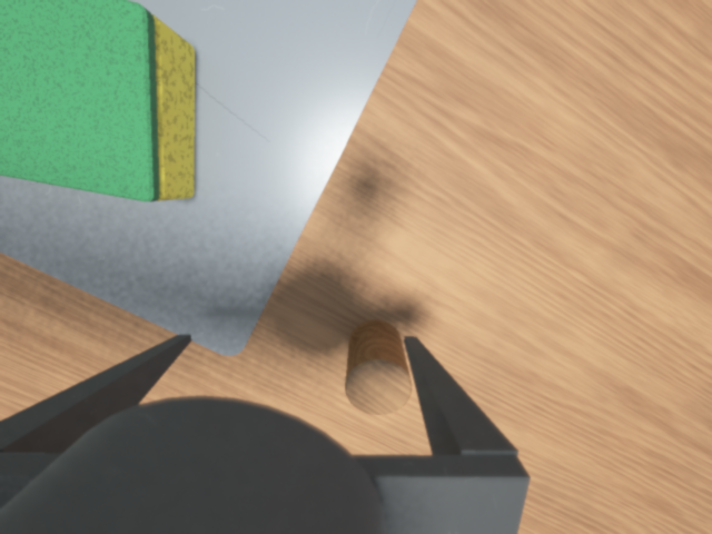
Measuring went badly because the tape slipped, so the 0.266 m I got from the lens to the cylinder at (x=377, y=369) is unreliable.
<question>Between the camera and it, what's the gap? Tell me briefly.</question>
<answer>Roughly 0.134 m.</answer>
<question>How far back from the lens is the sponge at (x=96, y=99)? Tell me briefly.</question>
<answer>I'd estimate 0.11 m.</answer>
